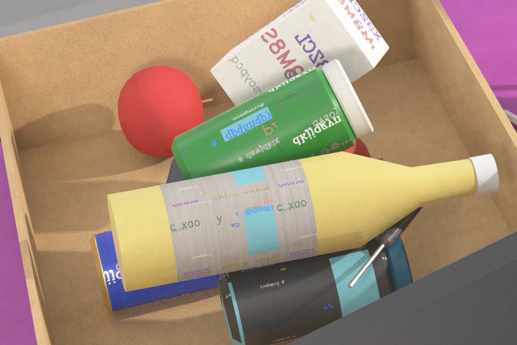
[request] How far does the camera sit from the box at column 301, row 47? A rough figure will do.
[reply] Around 1.9 m.
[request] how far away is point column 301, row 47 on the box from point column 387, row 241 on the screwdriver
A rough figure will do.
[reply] Around 0.2 m.
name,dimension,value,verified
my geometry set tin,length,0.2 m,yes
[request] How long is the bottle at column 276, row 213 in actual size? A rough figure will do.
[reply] Around 0.3 m.
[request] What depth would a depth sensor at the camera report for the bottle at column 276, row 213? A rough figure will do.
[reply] Around 1.7 m.
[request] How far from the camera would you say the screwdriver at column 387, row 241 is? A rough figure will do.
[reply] Around 1.8 m.
